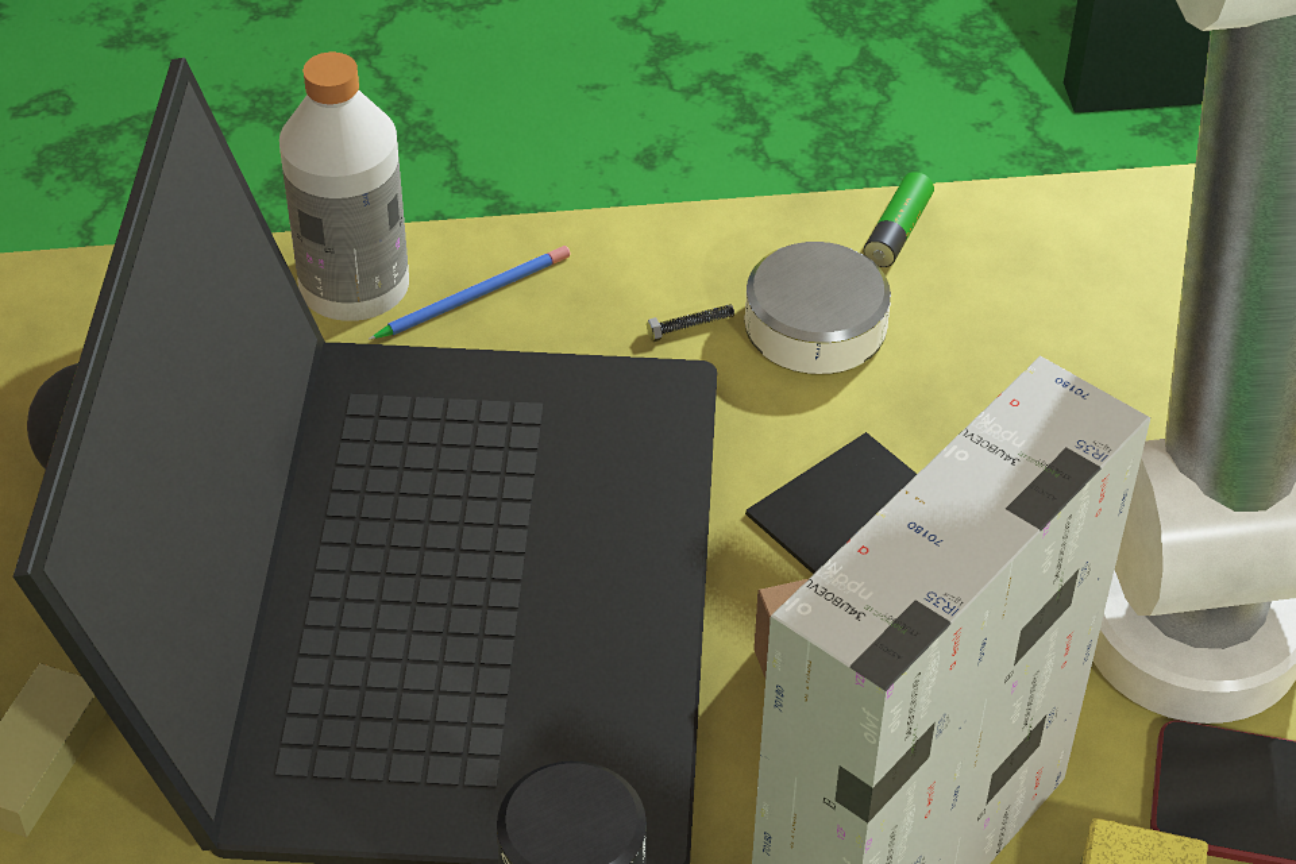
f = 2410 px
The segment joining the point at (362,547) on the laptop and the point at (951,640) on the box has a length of 44.5cm.
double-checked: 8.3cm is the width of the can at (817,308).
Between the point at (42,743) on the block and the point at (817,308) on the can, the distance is 50cm.
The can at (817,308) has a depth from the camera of 139.5cm.
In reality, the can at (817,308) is 8.3cm wide.
